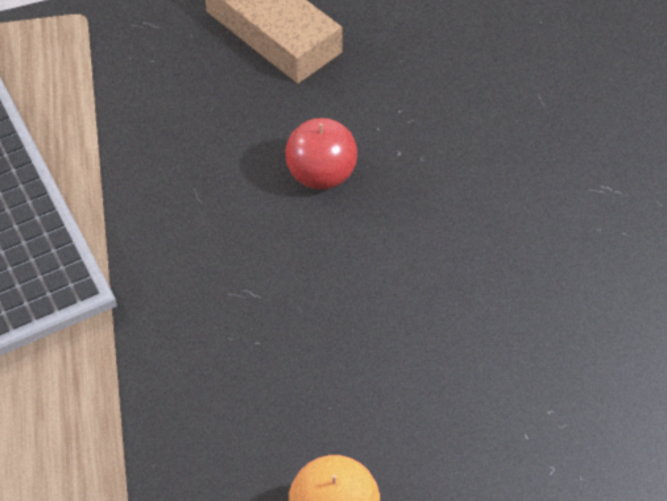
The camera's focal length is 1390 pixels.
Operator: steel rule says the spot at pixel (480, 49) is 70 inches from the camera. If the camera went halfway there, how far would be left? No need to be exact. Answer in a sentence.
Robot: That comes to 35 inches.
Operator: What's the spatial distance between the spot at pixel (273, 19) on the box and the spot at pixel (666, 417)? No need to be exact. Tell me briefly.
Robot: 27 inches
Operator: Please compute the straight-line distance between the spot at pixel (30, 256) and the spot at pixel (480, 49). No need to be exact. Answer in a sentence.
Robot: I get 25 inches.
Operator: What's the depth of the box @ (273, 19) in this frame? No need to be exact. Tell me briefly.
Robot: 69 inches.
